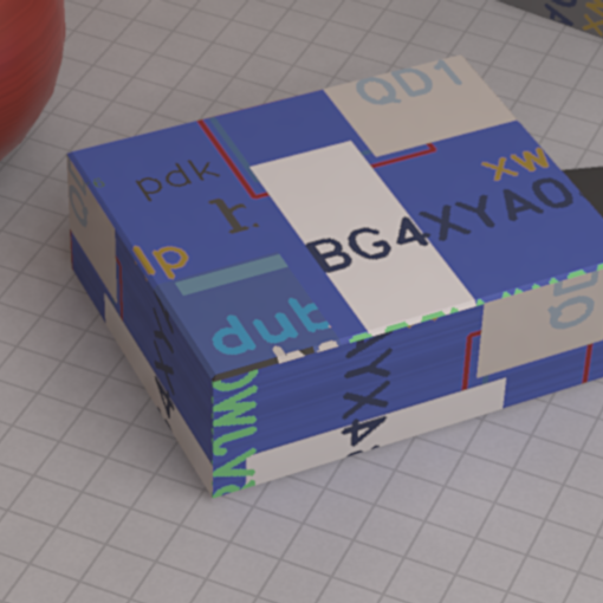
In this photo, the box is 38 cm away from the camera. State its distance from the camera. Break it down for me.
Distance = 38.0 cm (as stated)
There's nothing to calculate: the depth is 38.0 cm.
